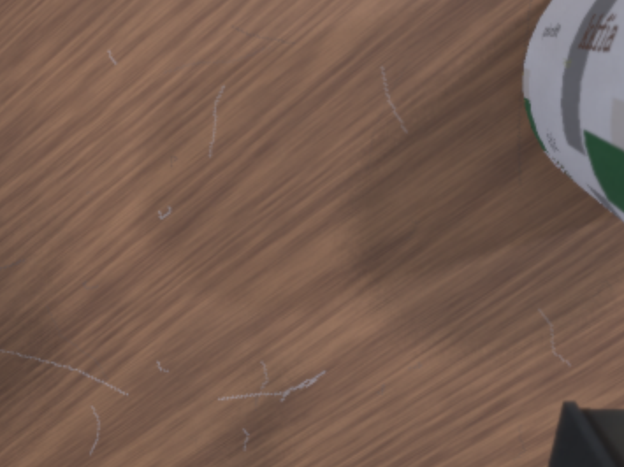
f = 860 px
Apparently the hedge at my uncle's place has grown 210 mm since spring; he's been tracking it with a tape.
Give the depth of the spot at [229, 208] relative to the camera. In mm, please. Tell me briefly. The camera sees the spot at [229, 208] at a depth of 247 mm.
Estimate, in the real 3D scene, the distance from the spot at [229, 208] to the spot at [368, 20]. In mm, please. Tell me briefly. The Euclidean distance from the spot at [229, 208] to the spot at [368, 20] measures 65 mm.
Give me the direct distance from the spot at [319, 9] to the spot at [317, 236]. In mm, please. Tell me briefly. As the crow flies, the spot at [319, 9] to the spot at [317, 236] is 63 mm.
